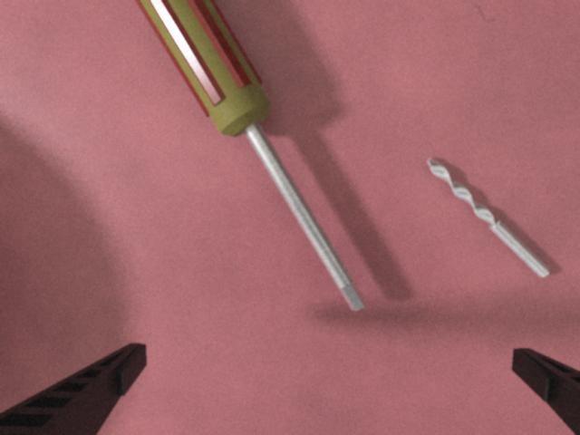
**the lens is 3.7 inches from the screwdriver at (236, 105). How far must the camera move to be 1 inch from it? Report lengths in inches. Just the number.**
2.7

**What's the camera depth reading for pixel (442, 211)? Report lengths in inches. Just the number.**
4.4

